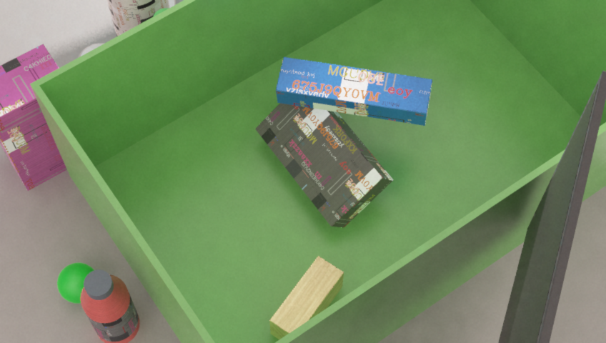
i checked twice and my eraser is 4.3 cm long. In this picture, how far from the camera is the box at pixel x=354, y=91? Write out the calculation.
Actual size ~ 18.3 cm
Opposite edges: (279, 79), (429, 102)
Size in the image = sqrt((429 - 279)**2 + (102 - 79)**2) = 152 px
Focal length ~ 1030 px
Depth = focal length * actual size / size in the image = 1030 * 18.3 / 152 = 124.0 cm
